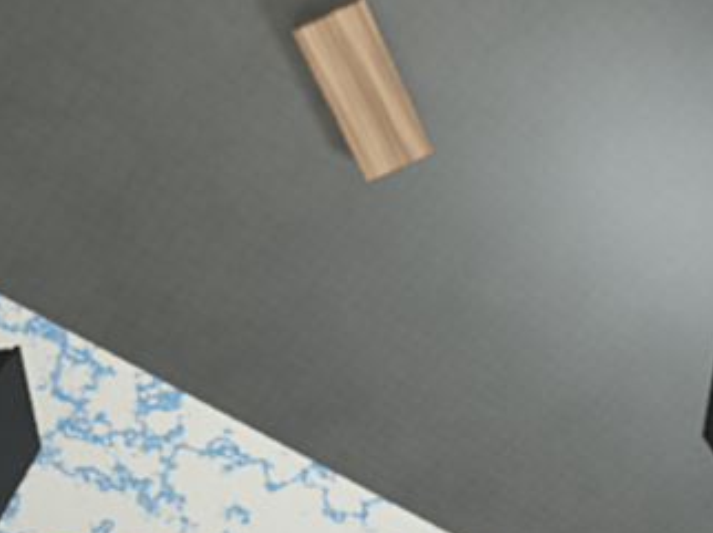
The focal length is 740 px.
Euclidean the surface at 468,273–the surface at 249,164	0.127 m
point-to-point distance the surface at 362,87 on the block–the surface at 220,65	0.07 m
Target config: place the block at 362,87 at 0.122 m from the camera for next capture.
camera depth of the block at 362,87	0.319 m
